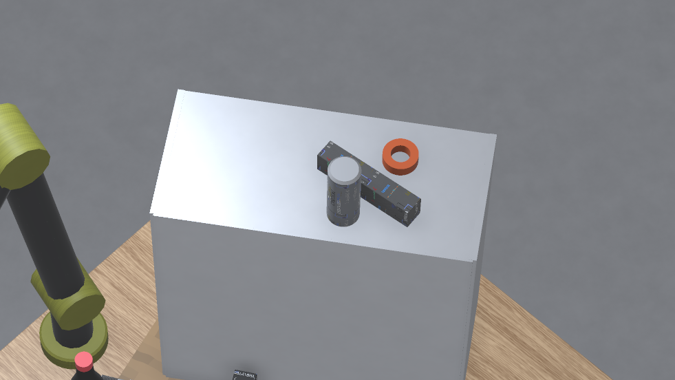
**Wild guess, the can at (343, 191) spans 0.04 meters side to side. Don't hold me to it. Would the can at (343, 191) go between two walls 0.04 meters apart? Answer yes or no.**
No

